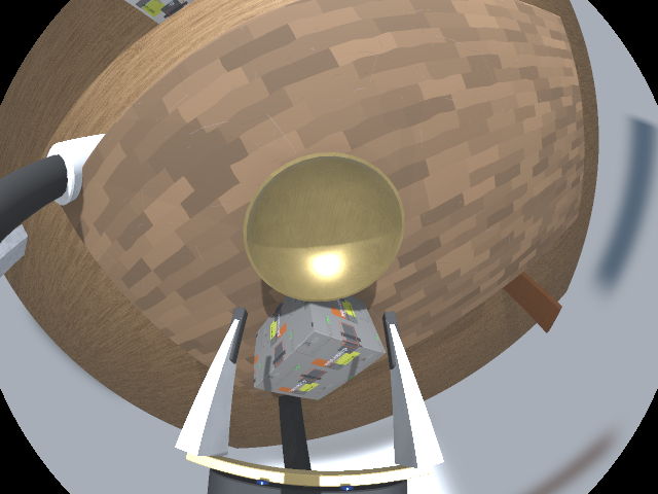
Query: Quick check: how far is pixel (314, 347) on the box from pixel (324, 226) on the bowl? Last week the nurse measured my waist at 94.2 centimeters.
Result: Approximately 13.4 centimeters.
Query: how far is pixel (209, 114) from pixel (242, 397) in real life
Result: Approximately 285.1 centimeters.
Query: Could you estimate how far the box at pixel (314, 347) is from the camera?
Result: Approximately 21.4 centimeters.
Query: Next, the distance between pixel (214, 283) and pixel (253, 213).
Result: Approximately 14.2 centimeters.
